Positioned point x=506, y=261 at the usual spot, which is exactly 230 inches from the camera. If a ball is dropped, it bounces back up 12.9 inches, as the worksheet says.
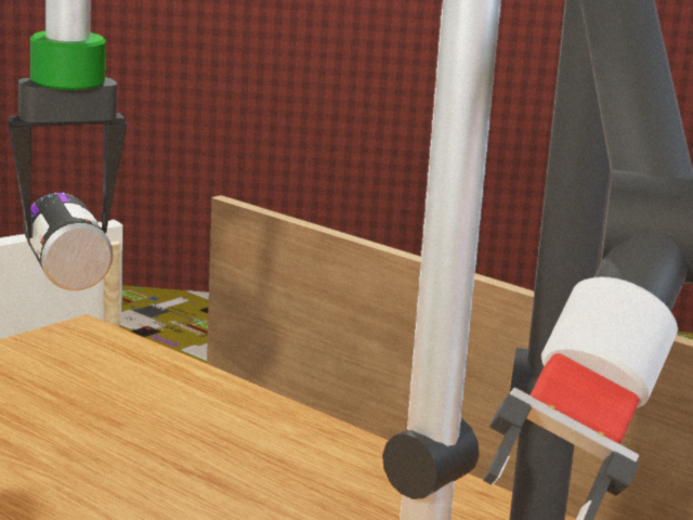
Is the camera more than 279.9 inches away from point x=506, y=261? no
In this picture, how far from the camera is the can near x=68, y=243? 73.1 inches
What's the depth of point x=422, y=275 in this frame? 58.3 inches
